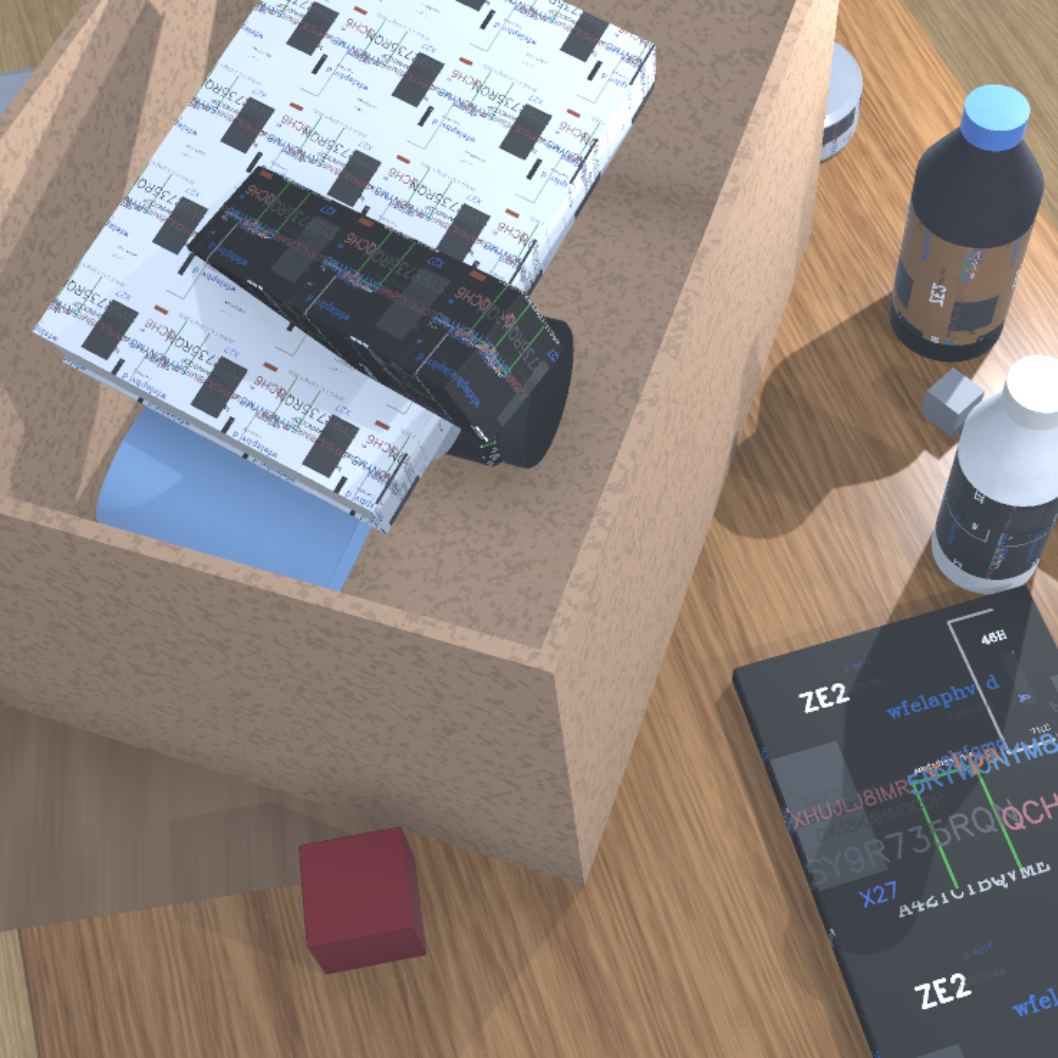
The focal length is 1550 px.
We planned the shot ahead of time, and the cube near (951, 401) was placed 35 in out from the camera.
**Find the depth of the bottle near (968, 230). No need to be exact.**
33 in

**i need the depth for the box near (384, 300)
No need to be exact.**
25 in

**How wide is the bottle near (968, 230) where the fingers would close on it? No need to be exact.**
3 in

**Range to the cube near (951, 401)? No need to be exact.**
35 in

